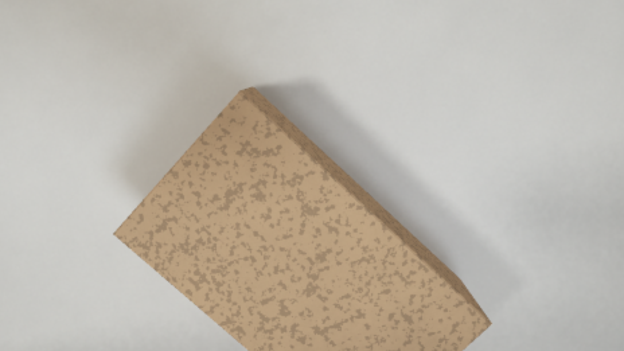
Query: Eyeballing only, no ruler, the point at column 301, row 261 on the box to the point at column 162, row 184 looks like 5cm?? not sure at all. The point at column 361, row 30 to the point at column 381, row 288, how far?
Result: 13cm.
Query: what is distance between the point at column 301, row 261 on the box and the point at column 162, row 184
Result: 7cm.
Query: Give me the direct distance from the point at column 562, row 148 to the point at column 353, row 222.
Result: 13cm.
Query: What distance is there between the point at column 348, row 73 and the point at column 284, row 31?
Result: 4cm.
